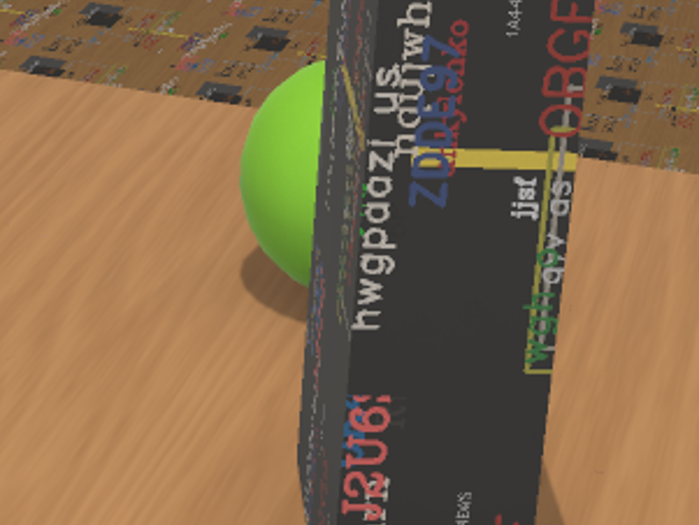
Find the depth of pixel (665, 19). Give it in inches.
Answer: 112.3 in.
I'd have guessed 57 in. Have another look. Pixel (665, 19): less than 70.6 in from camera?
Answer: No.
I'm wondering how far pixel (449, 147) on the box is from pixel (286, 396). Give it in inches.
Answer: 6.1 in.
